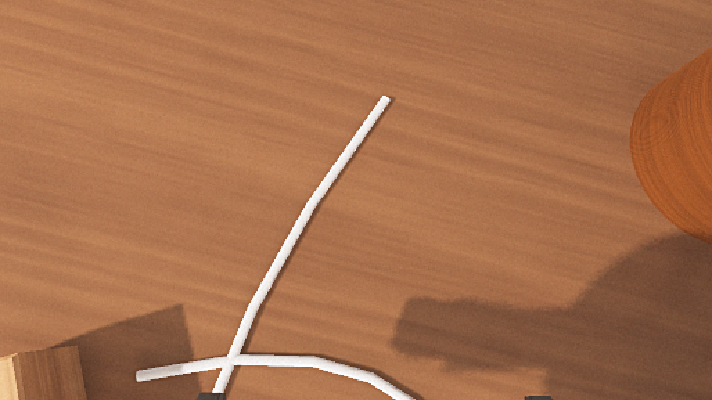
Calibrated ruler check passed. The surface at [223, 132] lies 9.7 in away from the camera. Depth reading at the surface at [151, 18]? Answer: approx. 10.2 in
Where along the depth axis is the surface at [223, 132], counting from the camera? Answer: 9.7 in
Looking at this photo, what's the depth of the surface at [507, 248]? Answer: approx. 9.6 in
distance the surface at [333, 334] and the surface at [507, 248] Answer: approx. 3.9 in
